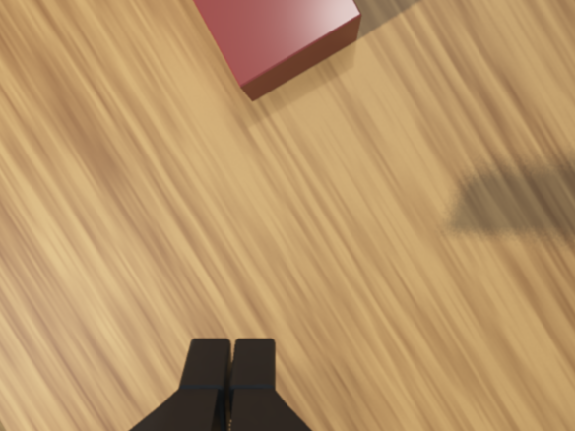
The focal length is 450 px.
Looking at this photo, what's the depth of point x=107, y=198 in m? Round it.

I'd estimate 0.2 meters.

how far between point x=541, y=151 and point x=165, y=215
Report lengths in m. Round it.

Approximately 0.15 meters.

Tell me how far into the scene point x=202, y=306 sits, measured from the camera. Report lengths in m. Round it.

Its depth is about 0.2 meters.

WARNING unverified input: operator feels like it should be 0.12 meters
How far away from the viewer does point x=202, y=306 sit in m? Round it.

It's about 0.2 meters away.

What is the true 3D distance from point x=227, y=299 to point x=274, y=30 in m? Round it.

~0.11 meters

